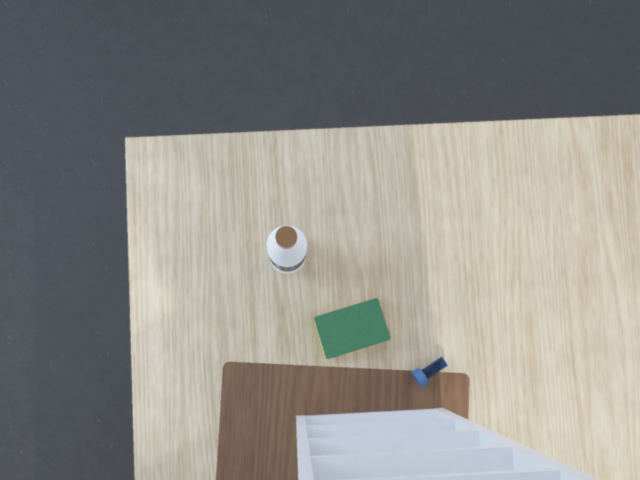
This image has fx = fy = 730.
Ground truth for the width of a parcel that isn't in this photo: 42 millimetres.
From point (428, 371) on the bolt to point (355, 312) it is 152 millimetres.
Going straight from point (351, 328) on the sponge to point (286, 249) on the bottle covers 234 millimetres.
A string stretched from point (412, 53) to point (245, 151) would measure 1177 millimetres.
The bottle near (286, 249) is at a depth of 1019 millimetres.
